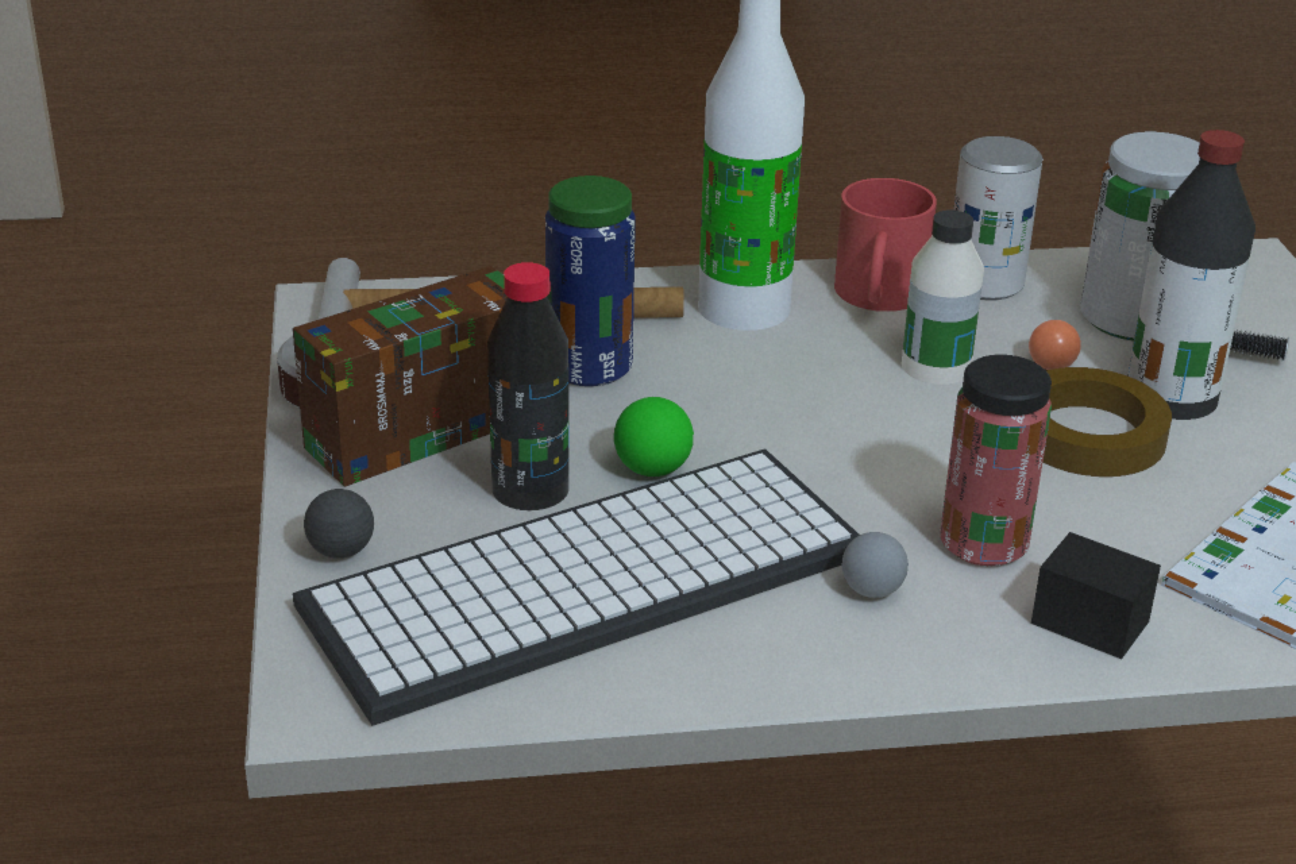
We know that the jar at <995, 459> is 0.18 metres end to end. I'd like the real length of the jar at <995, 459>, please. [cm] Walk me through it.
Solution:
Physical size = 18.0 cm (your figure)
So the length is 18.0 cm.
